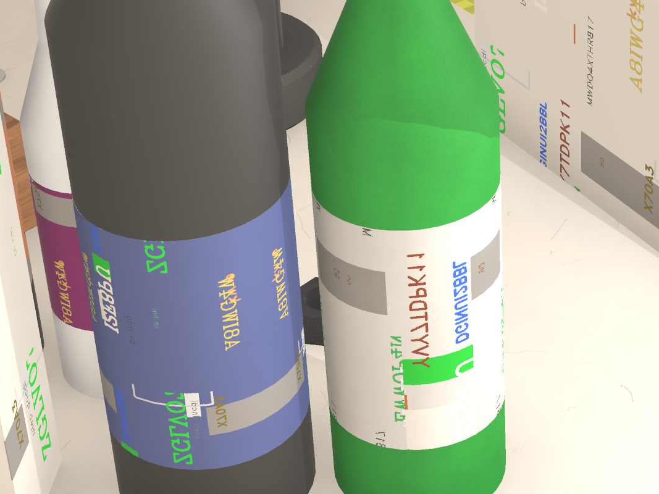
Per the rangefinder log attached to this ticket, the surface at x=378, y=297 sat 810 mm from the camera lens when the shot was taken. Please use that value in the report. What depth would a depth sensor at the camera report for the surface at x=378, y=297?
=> 810 mm
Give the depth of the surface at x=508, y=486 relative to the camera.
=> 889 mm
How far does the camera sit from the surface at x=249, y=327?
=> 818 mm
